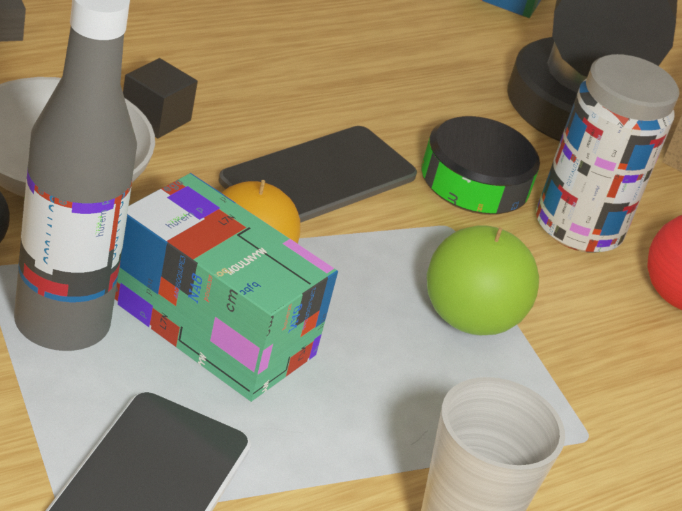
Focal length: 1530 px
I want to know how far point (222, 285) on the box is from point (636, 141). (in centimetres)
32.7 centimetres

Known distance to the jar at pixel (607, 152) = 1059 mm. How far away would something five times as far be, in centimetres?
529.5 centimetres

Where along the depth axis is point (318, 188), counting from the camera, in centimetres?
110 centimetres

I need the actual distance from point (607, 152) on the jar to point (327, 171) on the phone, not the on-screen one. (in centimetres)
20.4 centimetres

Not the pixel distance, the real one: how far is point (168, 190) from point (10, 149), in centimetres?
17.1 centimetres

